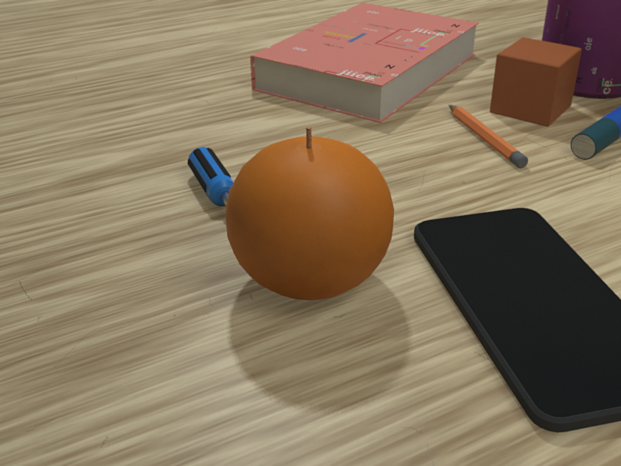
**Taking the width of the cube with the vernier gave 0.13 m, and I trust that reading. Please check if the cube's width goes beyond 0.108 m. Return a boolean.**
true

